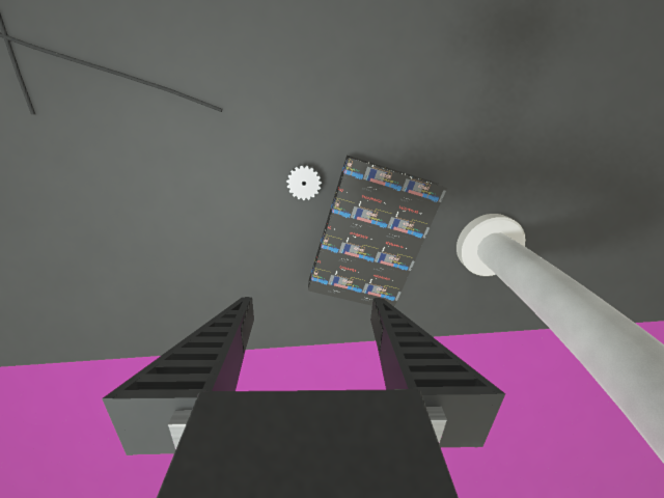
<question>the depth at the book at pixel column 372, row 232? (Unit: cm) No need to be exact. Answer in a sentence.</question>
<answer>The camera is 39 cm from the book at pixel column 372, row 232.</answer>
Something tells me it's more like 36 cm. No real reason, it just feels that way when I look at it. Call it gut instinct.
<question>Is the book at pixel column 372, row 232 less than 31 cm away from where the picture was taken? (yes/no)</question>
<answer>No</answer>
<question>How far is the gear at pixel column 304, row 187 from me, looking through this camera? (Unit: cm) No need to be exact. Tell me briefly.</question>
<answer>Depth: 38 cm.</answer>
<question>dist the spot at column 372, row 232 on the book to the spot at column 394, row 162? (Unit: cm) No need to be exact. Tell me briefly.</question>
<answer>Somewhere around 10 cm.</answer>
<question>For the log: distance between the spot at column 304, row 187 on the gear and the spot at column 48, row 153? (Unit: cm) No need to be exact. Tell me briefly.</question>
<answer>approx 32 cm</answer>
